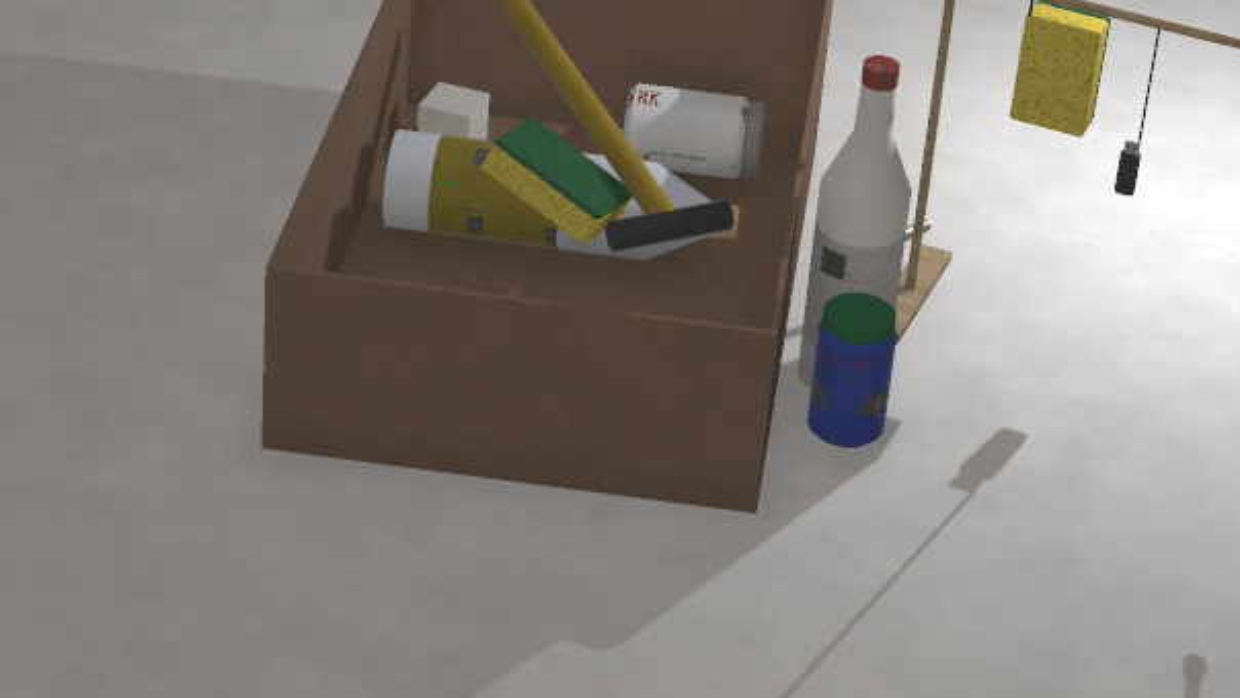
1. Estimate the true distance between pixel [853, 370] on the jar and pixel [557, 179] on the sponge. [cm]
33
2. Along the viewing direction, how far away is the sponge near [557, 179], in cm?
278
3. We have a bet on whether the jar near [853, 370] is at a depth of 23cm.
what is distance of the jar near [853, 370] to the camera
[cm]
264
